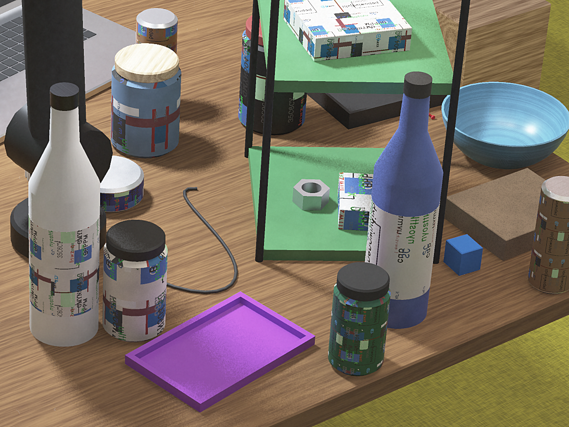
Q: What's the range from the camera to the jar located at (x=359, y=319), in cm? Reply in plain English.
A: 219 centimeters from the camera.
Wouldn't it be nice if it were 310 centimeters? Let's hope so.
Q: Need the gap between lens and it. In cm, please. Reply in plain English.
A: About 219 centimeters.
